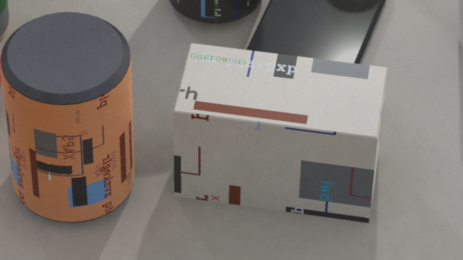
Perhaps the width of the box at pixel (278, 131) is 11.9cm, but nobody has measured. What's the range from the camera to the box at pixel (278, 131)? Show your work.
Real span ≈ 11.8 cm
Endpoints: (174, 119), (379, 145)
Apparent span = √((379 - 174)² + (145 - 119)²) = 207 px
Focal length ≈ 1830 px
Distance from the camera = focal length × real span / apparent span = 1830 × 11.8 / 207 = 104.3 cm
